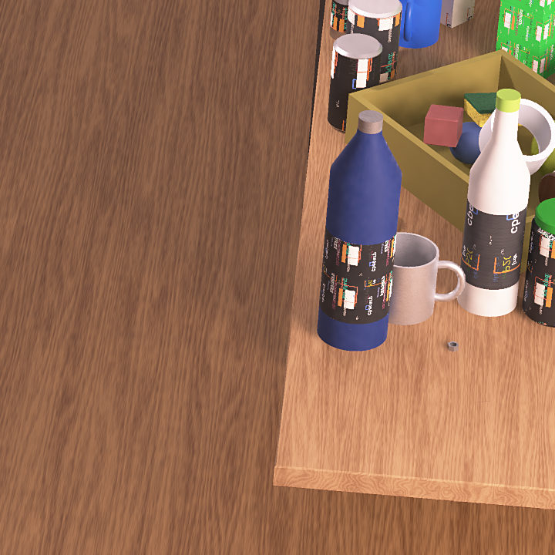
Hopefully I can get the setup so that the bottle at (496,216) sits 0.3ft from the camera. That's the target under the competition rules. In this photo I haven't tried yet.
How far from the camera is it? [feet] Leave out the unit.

17.7

